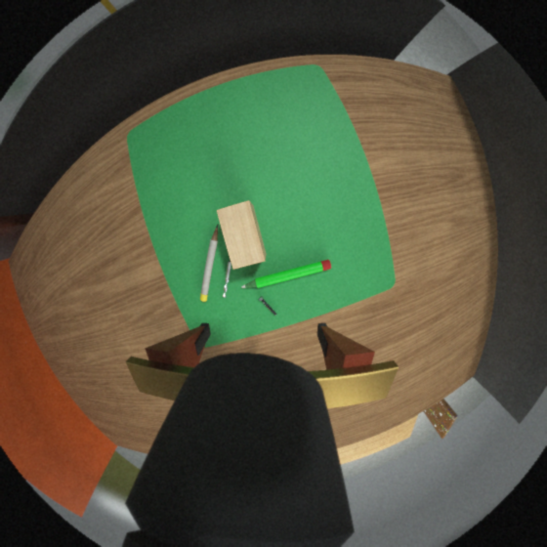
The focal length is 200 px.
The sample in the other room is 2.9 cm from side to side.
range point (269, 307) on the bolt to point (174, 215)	21.2 cm
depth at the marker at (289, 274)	29.4 cm
